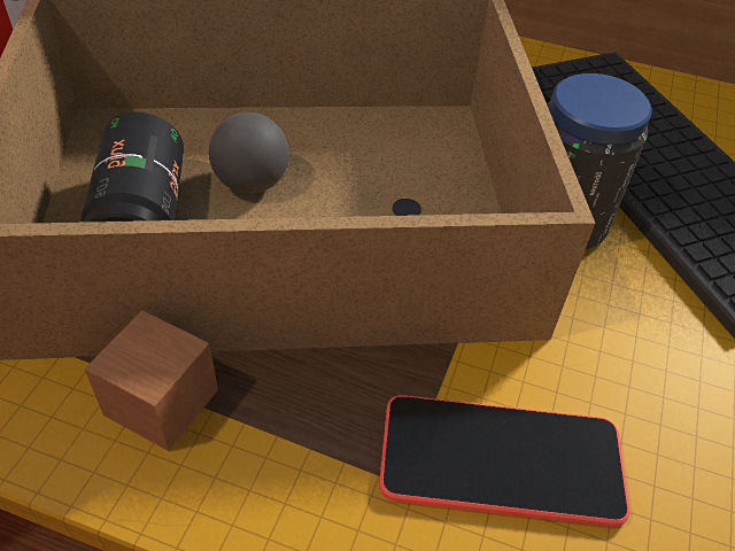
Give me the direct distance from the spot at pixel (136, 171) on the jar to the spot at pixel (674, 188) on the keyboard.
Approximately 450 mm.
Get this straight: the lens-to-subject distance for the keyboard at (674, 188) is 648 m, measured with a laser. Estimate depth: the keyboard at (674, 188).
About 648 mm, going by the photo. Is 648 m a typo?
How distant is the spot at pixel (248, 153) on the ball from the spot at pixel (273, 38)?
roughly 141 mm
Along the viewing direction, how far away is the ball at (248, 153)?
It's roughly 589 mm from the lens.
